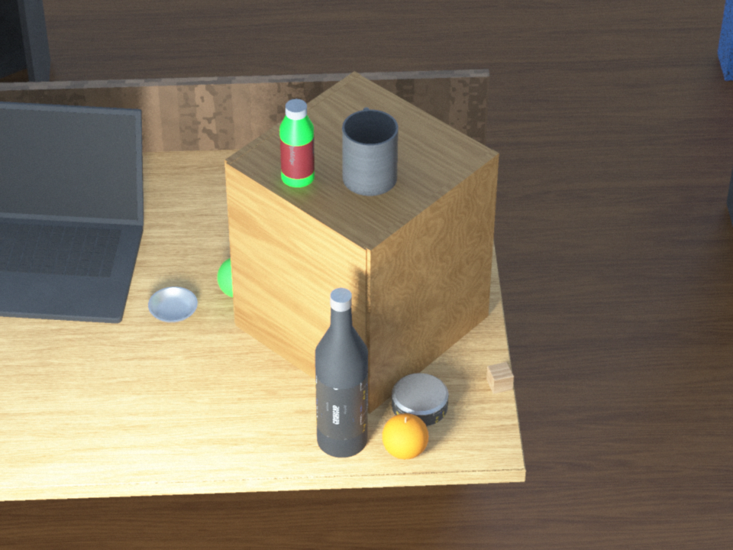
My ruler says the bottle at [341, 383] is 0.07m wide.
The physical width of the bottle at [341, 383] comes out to 0.07m.
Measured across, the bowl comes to 0.07m.
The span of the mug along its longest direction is 0.12m.
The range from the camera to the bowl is 2.99m.
